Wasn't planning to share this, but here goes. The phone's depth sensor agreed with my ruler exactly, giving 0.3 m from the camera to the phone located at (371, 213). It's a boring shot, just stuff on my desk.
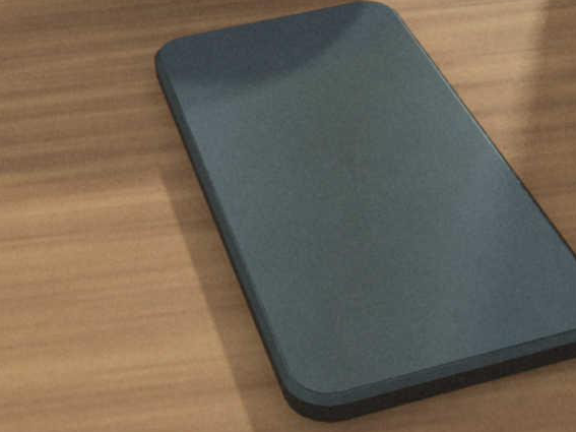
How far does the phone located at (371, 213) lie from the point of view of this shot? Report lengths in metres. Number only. 0.3
